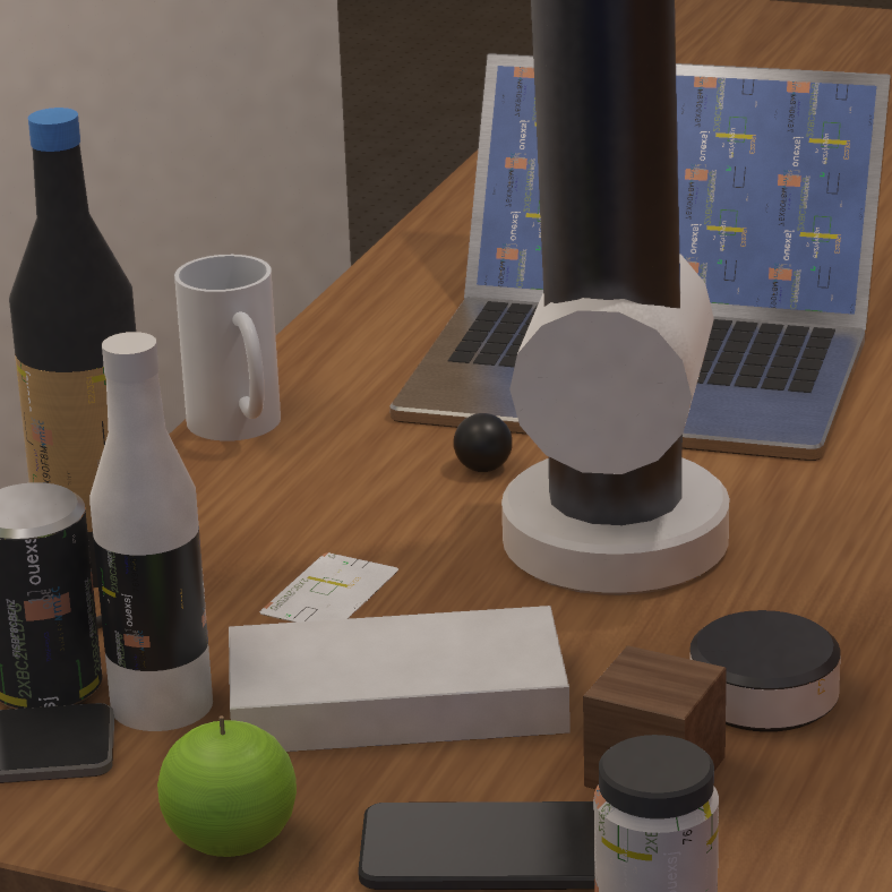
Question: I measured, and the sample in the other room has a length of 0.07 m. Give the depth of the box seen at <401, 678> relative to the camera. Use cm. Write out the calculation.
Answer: Real size ≈ 19.0 cm
Opposite edges: (229, 691), (564, 669)
Apparent size = sqrt((564 - 229)^2 + (691 - 669)^2) = 336 px
Focal length ≈ 2760 px
Depth = focal length * real size / apparent size = 2760 * 19.0 / 336 = 156.1 cm
